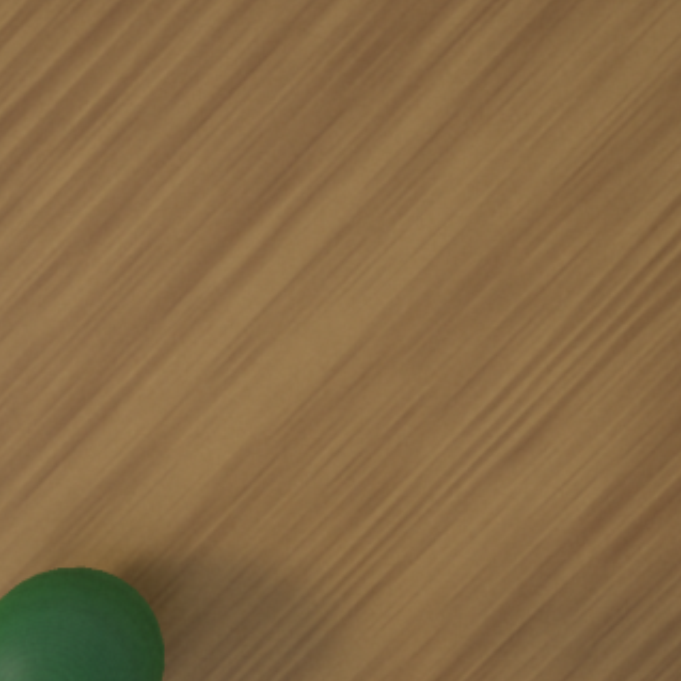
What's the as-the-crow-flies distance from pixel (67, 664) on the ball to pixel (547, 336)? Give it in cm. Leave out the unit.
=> 13.6
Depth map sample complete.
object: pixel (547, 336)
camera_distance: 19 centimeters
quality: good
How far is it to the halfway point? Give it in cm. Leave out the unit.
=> 9.5
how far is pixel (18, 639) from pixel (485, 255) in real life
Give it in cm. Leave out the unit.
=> 14.3
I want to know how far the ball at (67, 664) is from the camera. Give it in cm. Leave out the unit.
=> 13.5
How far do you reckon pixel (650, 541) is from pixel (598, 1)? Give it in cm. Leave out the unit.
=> 13.8
